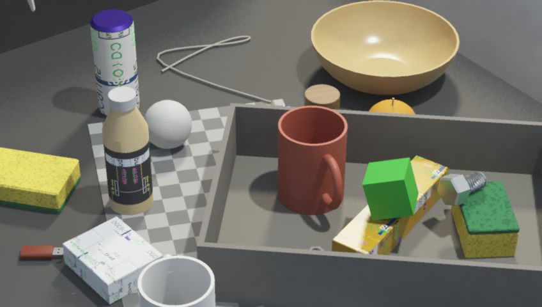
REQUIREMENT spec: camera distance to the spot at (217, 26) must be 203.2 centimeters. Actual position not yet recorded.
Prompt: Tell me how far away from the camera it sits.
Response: 168.3 centimeters

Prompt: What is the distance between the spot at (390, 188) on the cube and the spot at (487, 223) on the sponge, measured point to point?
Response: 11.5 centimeters

